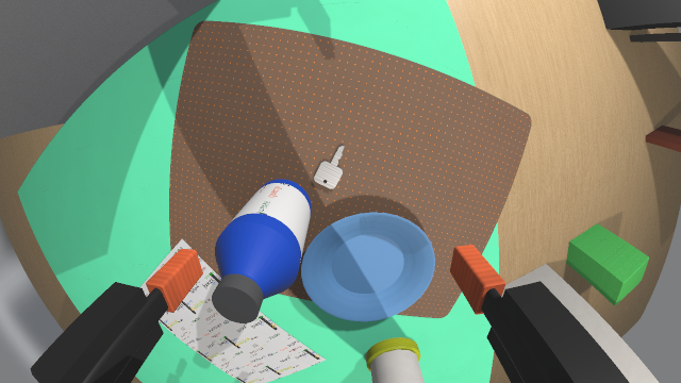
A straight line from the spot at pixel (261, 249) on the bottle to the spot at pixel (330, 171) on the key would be 13.2 cm long.
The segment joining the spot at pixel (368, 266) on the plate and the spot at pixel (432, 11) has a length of 30.6 cm.
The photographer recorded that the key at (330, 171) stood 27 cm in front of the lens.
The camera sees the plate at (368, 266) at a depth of 30.7 cm.
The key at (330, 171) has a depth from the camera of 27 cm.
